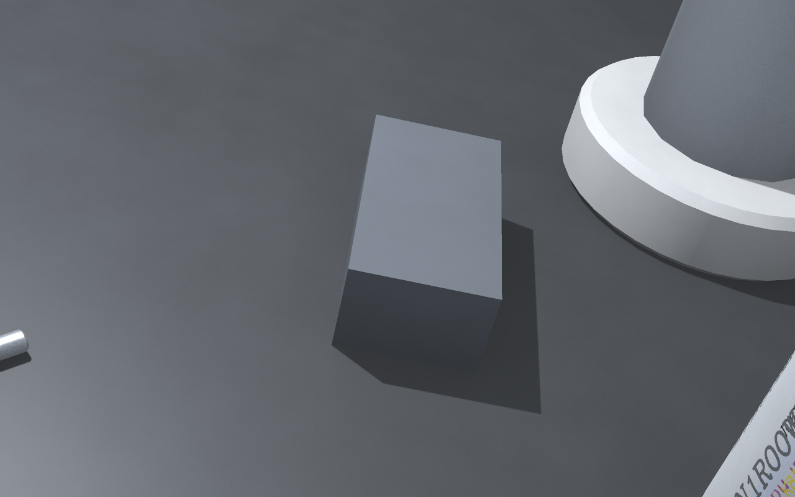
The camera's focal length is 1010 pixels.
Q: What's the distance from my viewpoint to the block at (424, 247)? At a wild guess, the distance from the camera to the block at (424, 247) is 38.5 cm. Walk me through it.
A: Actual size ≈ 5.3 cm
Edge pixels: (352, 229), (501, 258)
Size in pixels = sqrt((501 - 352)^2 + (258 - 229)^2) = 152 px
Depth = focal length * actual size / size in pixels = 1010 * 5.3 / 152 = 35.2 cm
